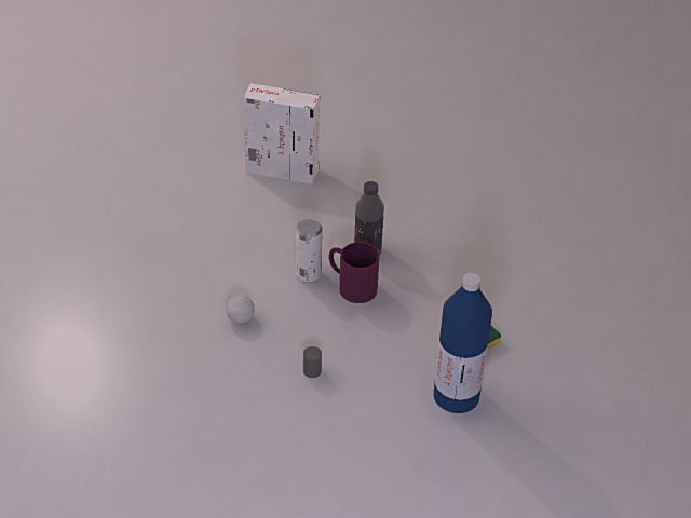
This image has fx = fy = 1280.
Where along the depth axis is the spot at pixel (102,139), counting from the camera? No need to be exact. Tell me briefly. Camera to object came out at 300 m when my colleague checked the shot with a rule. That 300 m doesn't fit this picture. I'd estimate 296 centimetres.
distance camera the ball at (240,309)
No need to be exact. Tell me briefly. It's roughly 251 centimetres from the lens.
